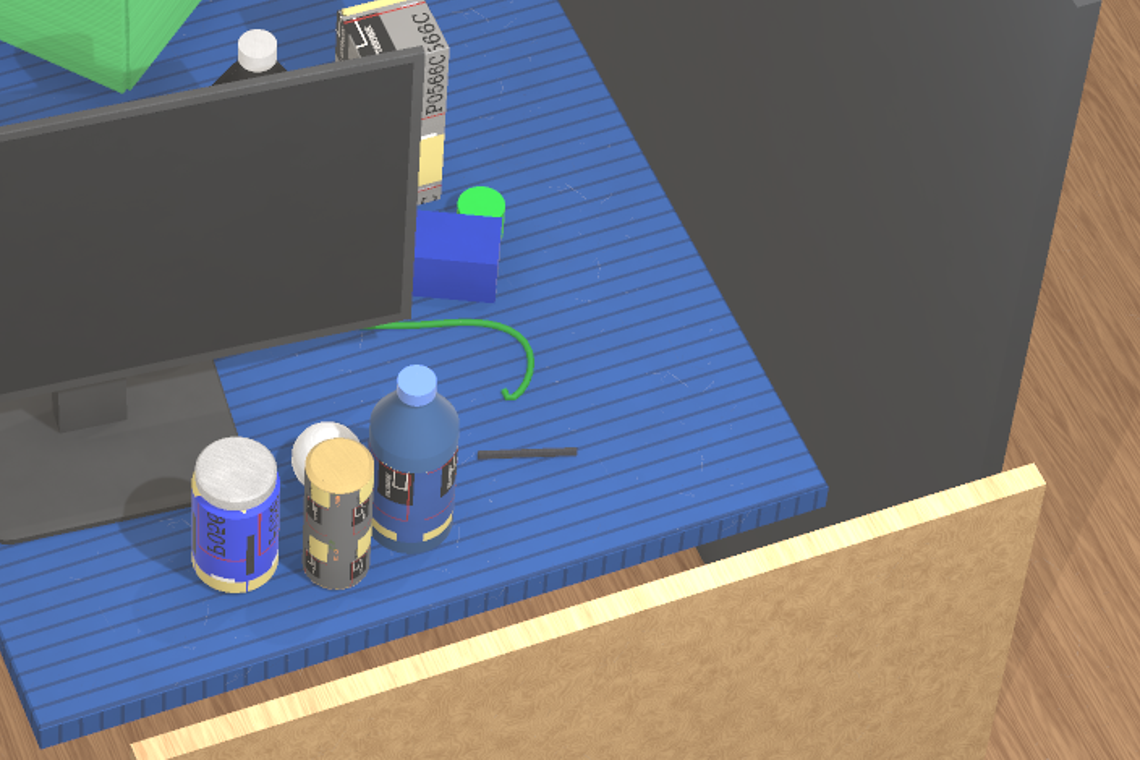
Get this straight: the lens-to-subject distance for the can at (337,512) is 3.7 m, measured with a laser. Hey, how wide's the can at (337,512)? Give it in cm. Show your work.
Distance from the camera ≈ 370.0 cm (given)
Edges: (303, 512), (371, 514)
Size in pixels = sqrt((371 - 303)^2 + (514 - 512)^2) = 68 px
Focal length ≈ 4790 px
Real size = distance from the camera * size in pixels / focal length = 370.0 * 68 / 4790 = 5.3 cm
